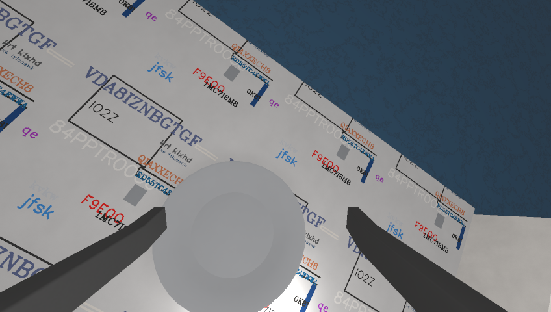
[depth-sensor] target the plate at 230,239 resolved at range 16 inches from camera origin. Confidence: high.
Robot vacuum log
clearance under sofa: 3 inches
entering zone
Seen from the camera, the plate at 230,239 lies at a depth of 16 inches.
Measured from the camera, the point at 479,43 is 92 inches away.
